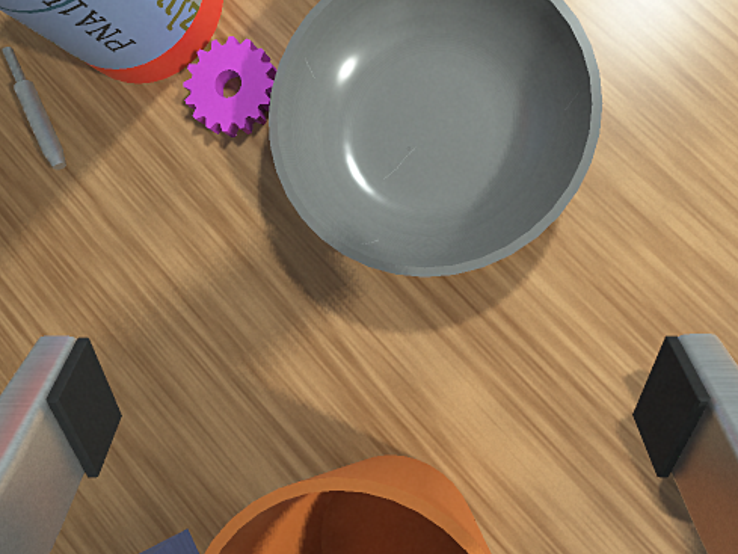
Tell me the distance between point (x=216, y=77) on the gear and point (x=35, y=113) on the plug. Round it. 8 centimeters
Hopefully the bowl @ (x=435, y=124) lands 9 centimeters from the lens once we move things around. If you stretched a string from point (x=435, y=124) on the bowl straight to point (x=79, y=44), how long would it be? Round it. 12 centimeters
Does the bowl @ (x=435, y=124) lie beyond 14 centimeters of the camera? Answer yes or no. Yes
